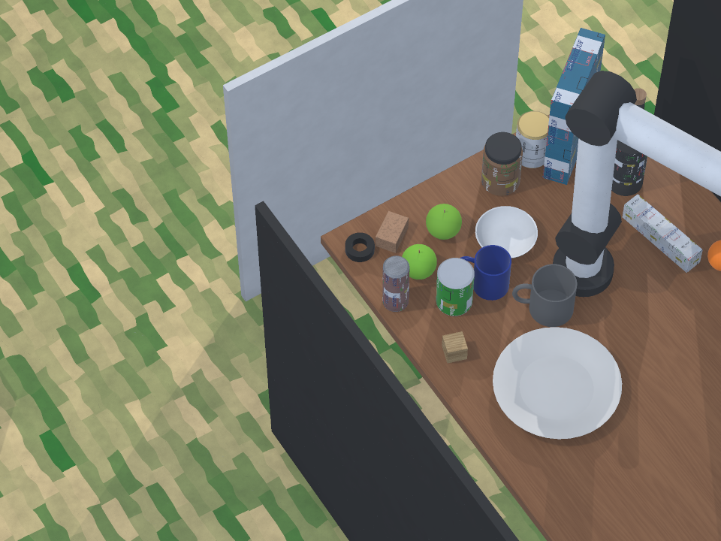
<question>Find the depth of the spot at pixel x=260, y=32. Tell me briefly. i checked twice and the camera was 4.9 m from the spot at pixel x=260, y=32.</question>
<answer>According to the information above, 4.9 m.</answer>
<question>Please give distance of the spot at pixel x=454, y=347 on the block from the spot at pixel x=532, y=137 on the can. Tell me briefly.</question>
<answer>0.41 m</answer>
